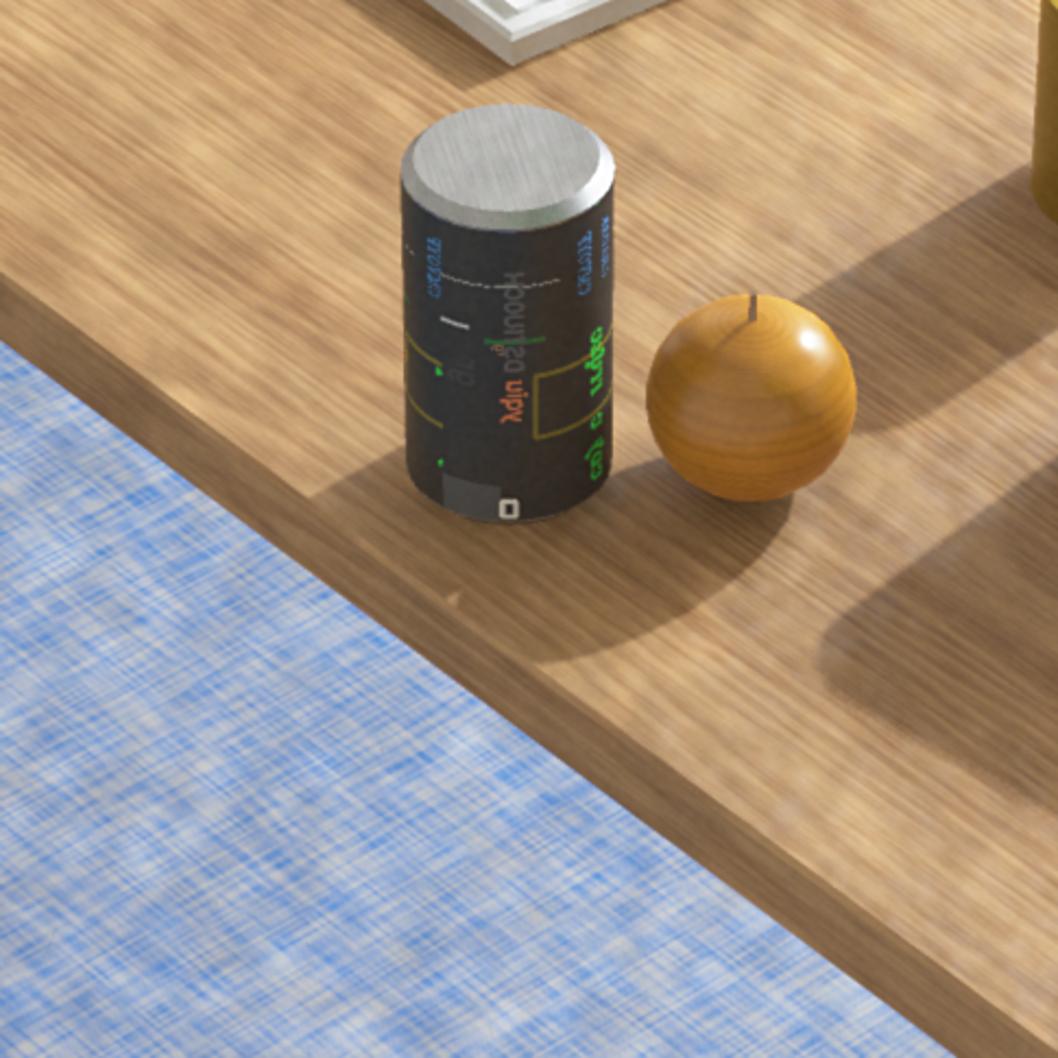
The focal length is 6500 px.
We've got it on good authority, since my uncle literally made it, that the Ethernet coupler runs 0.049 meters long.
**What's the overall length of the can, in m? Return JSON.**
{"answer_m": 0.13}

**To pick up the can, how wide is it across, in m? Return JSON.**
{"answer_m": 0.06}

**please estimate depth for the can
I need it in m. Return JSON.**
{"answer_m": 2}

